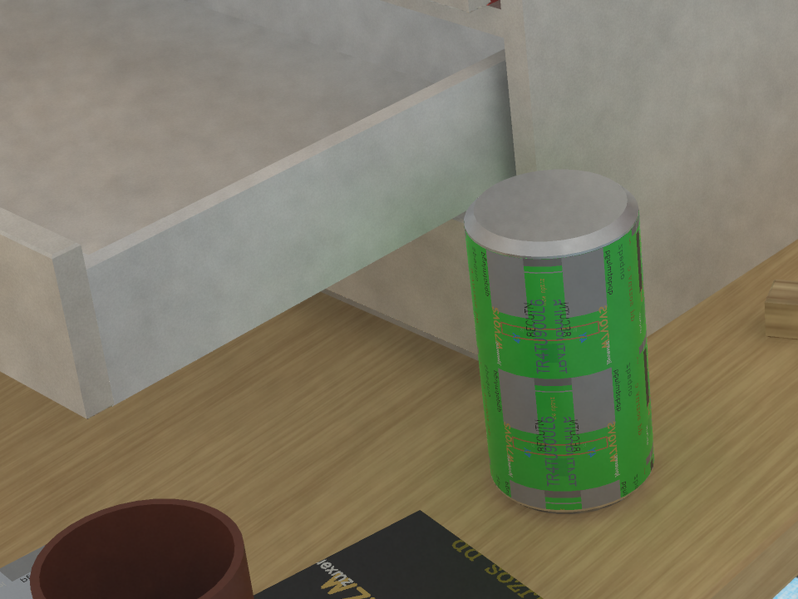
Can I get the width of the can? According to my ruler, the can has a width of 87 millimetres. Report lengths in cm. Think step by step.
True size = 8.7 cm (as stated)
So the width is 8.7 cm.
